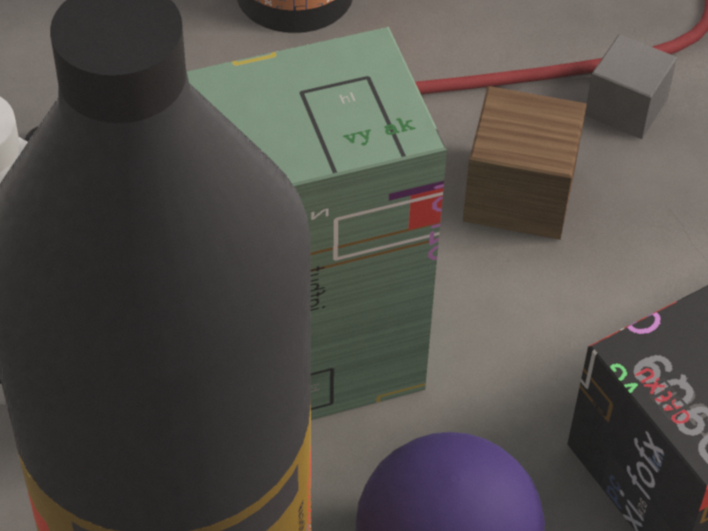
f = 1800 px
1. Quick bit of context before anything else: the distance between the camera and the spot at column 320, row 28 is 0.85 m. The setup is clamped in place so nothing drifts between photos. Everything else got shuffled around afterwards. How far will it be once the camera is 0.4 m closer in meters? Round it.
0.45
